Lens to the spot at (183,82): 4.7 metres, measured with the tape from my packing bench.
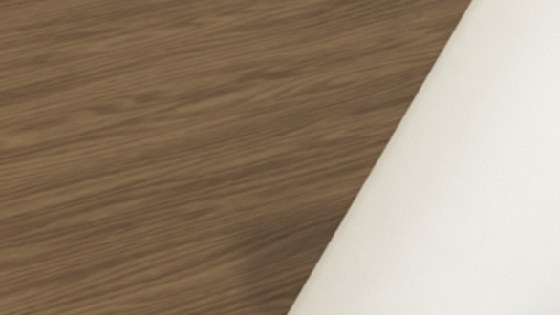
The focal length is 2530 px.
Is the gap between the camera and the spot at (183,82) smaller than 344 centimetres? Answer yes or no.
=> no
